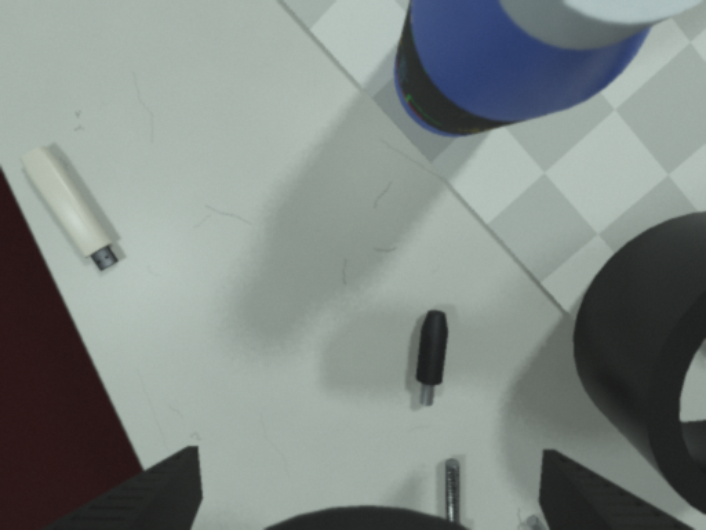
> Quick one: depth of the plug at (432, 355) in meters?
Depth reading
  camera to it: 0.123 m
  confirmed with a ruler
0.123 m
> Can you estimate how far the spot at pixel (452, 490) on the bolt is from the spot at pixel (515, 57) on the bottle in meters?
0.123 m
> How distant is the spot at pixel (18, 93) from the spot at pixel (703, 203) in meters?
0.181 m
